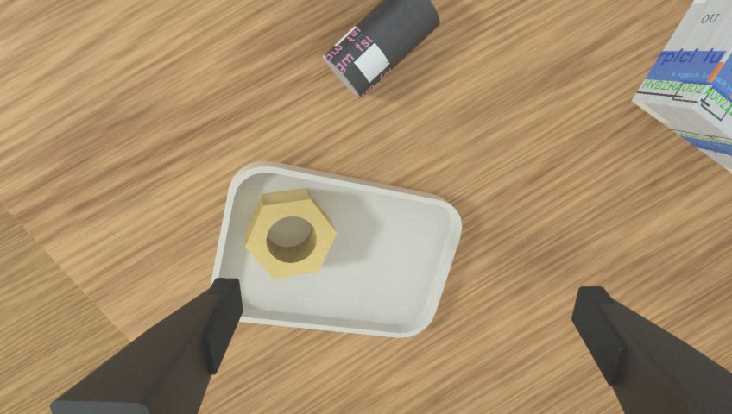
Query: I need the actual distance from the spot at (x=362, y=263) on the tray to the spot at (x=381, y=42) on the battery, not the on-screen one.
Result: 11.9 cm
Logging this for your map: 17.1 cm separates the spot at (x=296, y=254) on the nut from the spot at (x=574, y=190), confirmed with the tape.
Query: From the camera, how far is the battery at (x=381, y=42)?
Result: 20.5 cm
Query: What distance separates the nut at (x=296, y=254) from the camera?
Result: 23.8 cm
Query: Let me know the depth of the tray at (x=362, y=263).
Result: 26.2 cm
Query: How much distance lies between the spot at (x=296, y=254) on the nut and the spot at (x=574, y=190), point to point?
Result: 17.1 cm
